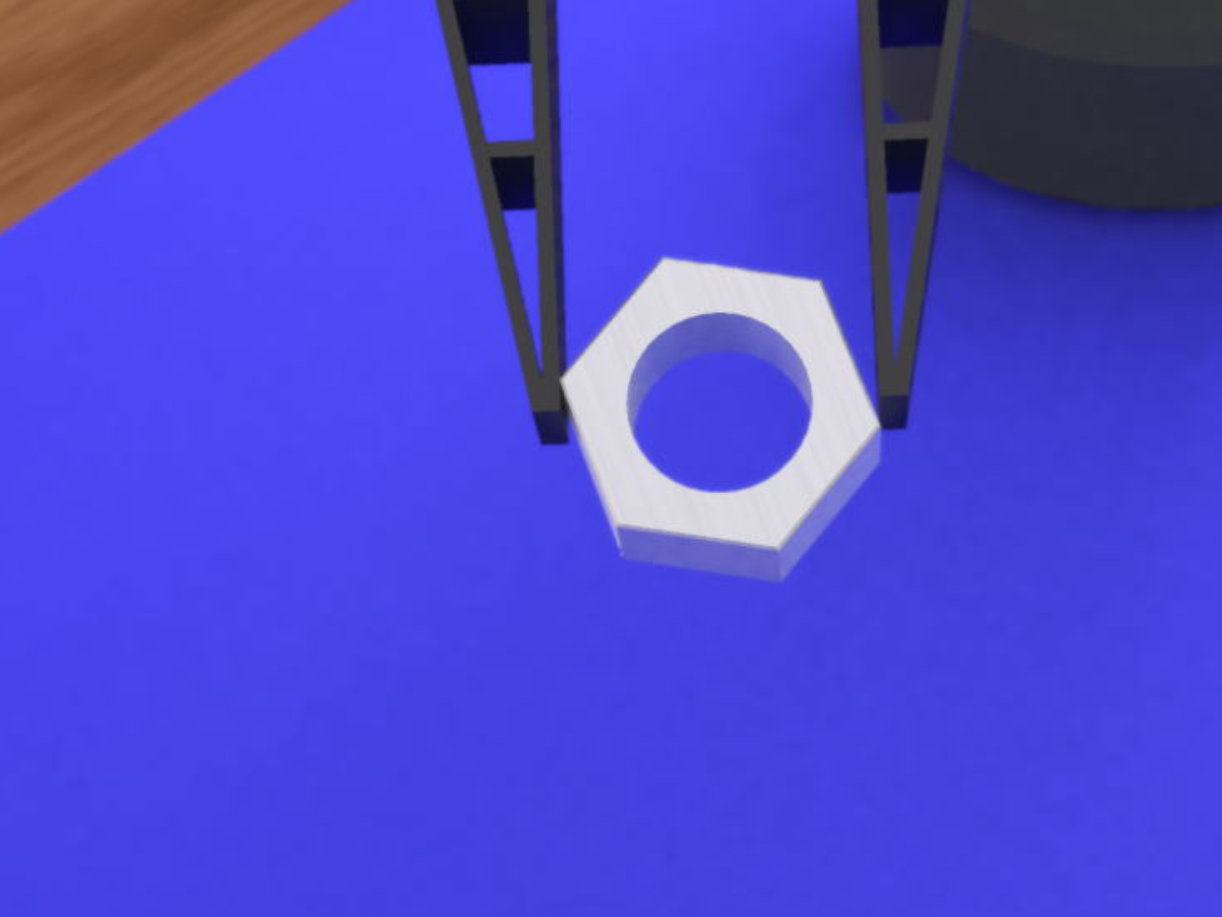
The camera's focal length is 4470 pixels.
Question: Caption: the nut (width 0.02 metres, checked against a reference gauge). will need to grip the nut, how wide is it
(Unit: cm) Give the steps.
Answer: True span: about 2.0 cm, as given
Answer: 2.0 cm
